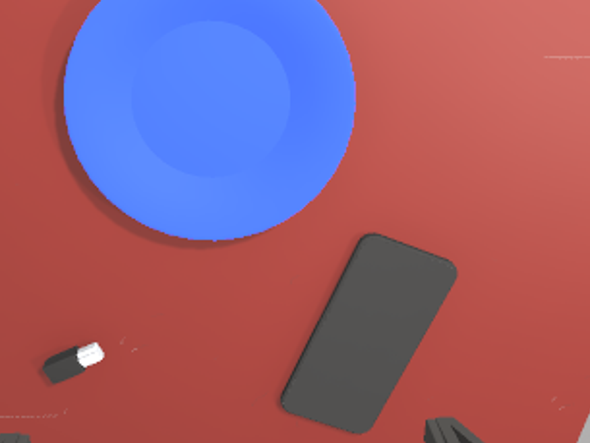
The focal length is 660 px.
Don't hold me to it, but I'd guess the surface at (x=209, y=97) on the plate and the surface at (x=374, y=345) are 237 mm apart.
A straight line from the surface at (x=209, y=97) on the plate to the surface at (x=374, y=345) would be 215 mm long.
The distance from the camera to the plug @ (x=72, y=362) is 460 mm.
